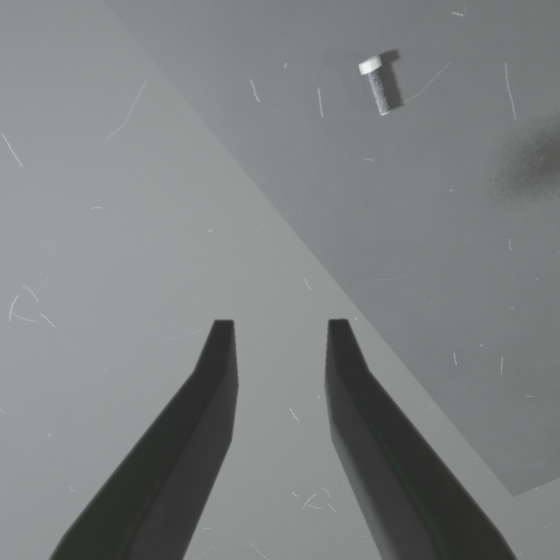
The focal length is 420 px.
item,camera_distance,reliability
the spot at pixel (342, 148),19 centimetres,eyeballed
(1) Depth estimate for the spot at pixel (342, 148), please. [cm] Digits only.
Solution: 16.9
